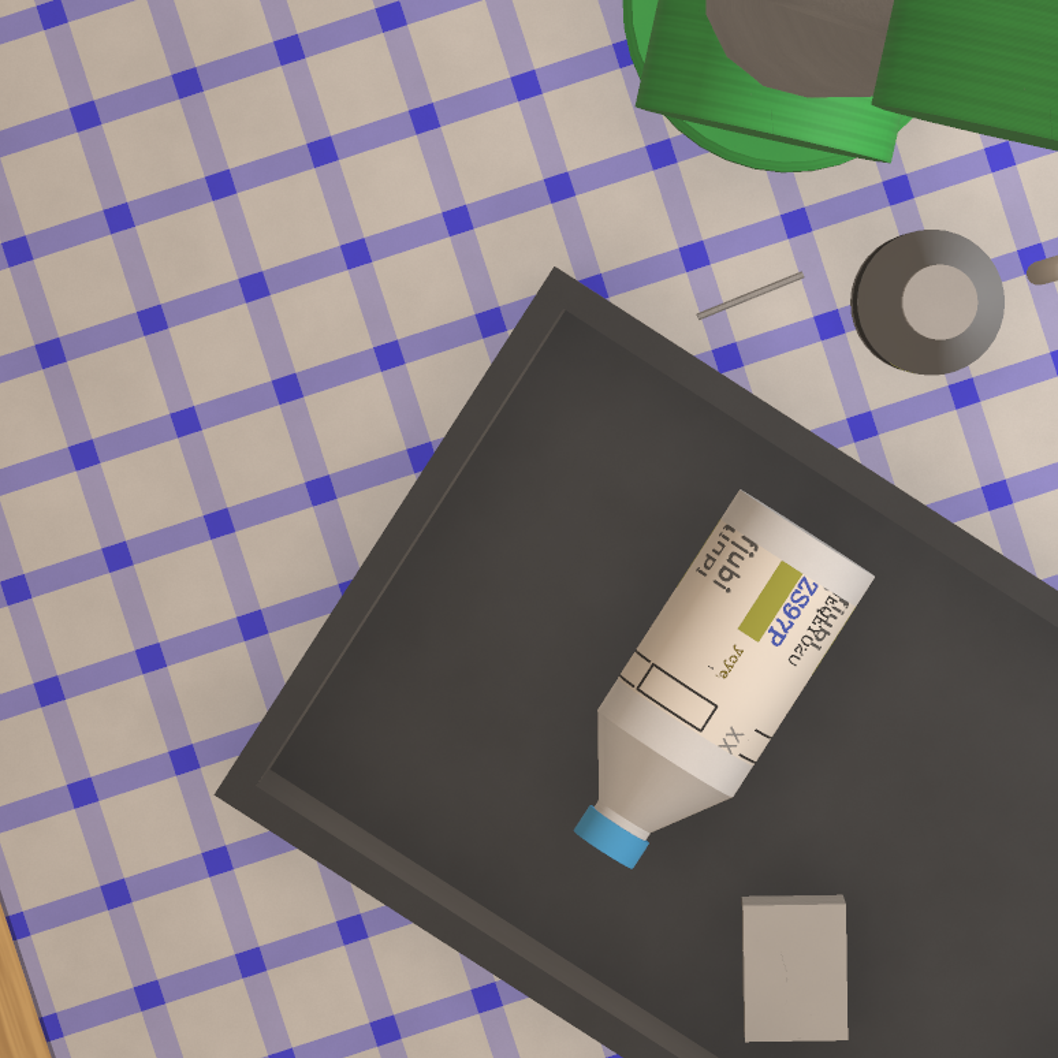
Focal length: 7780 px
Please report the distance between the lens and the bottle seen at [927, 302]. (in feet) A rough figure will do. 10 feet
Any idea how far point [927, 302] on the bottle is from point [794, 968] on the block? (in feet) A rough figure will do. 1 foot
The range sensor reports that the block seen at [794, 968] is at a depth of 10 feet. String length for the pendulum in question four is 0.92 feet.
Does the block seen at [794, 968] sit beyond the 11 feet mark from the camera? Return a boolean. false
